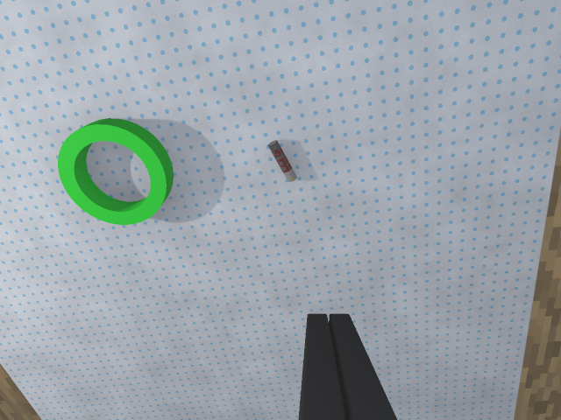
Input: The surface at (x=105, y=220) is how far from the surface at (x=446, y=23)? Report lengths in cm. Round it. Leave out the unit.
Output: 38
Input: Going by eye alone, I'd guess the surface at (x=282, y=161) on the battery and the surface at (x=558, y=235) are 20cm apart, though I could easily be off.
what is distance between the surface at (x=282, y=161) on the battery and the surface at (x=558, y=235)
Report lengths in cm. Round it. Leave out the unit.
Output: 111
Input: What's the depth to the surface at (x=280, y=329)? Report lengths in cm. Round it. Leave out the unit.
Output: 49
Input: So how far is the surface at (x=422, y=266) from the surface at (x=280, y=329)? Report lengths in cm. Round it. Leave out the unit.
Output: 20
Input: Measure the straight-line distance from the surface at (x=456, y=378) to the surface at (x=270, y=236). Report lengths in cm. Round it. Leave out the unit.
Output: 34
